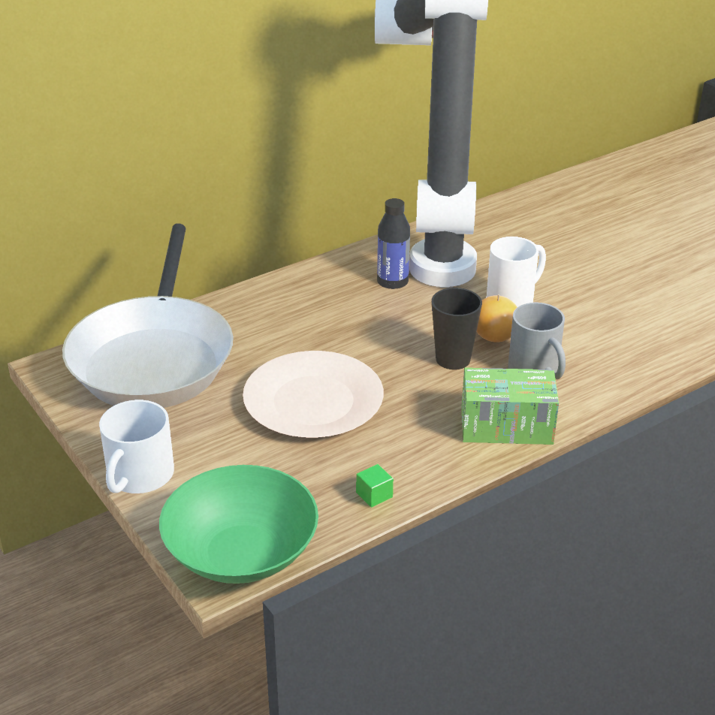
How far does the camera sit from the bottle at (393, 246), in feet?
6.2 feet.

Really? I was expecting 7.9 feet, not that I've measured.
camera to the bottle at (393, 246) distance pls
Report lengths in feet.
6.2 feet.

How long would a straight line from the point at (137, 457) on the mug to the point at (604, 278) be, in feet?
2.8 feet.

